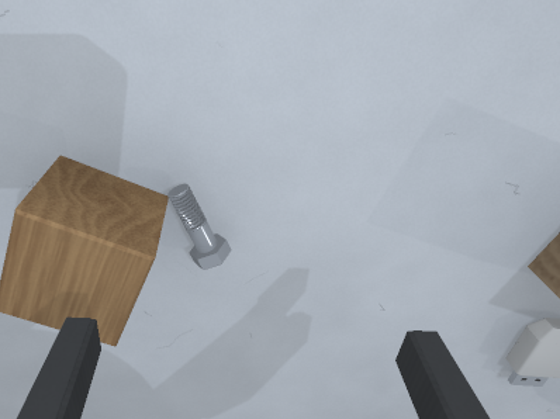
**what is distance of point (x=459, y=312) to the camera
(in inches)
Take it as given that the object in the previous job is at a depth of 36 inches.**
Close to 7.3 inches.

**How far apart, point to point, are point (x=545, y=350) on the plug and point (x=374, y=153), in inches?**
approx 4.5 inches

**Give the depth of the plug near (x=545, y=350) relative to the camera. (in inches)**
Close to 7.4 inches.

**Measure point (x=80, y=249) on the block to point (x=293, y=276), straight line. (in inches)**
That's roughly 3.3 inches.

